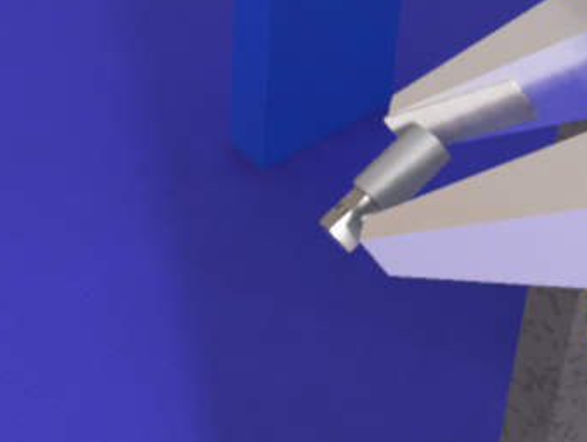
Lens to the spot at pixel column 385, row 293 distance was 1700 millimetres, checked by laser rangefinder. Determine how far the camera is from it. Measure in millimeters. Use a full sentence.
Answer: The spot at pixel column 385, row 293 is at a depth of 1700 millimetres.
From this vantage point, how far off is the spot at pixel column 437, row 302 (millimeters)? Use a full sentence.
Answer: Seen from the camera, the spot at pixel column 437, row 302 lies at a depth of 1695 millimetres.
